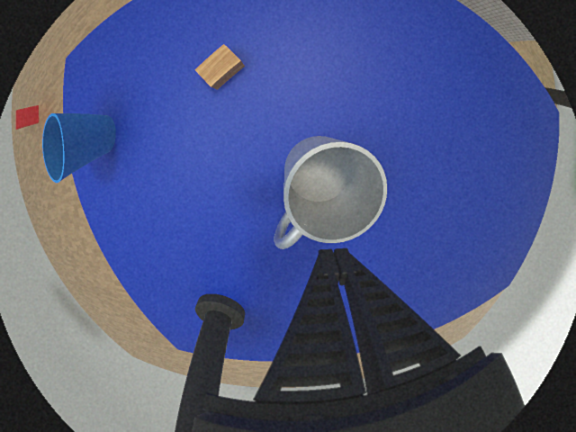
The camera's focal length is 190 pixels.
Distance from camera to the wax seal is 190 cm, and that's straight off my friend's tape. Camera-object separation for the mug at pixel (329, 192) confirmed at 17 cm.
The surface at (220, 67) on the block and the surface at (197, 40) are 5 cm apart.
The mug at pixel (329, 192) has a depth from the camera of 17 cm.
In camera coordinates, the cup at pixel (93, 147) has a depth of 11 cm.
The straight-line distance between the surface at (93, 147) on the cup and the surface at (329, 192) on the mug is 24 cm.
